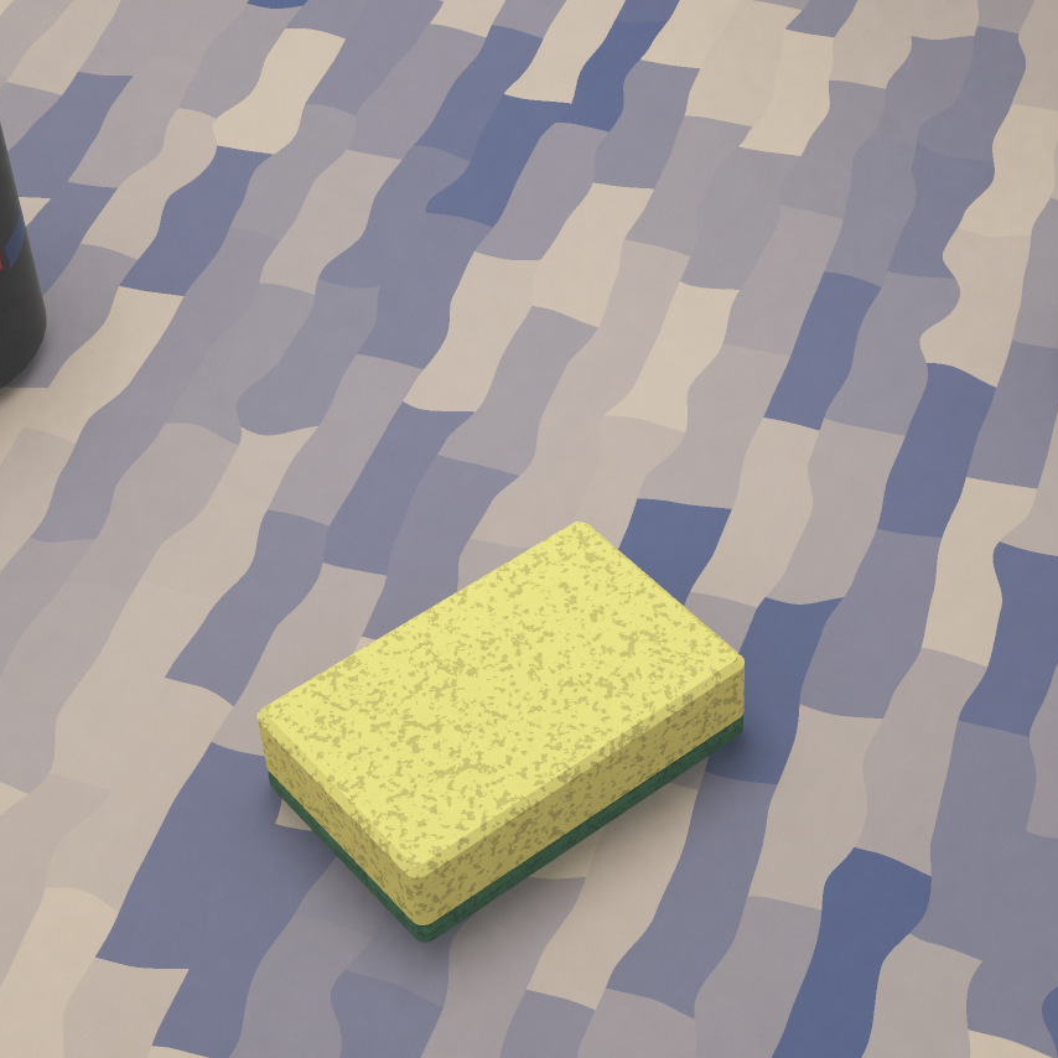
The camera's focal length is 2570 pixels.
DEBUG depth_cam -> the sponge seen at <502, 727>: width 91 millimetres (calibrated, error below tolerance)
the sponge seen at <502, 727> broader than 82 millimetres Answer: yes
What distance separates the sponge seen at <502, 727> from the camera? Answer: 802 millimetres
